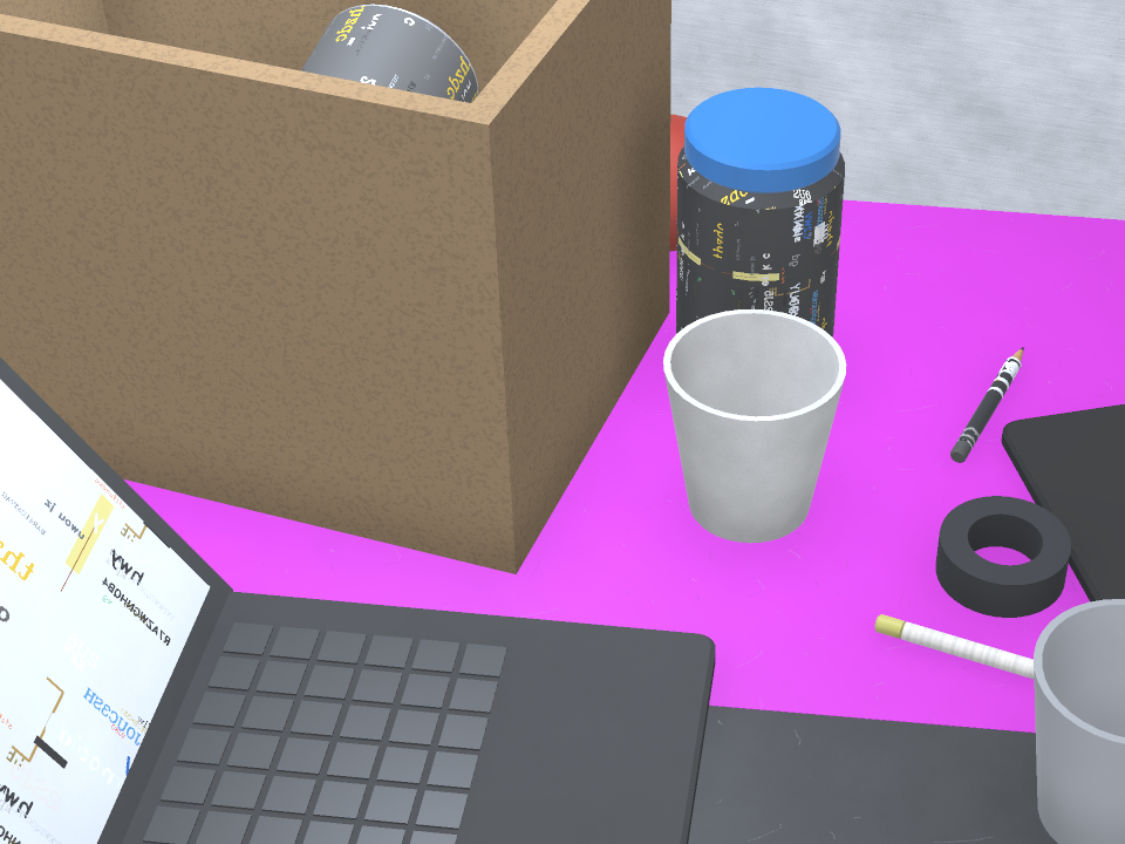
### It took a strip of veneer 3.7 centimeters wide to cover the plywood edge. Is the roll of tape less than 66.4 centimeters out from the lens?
nope

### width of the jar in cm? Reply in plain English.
About 7.3 centimeters.

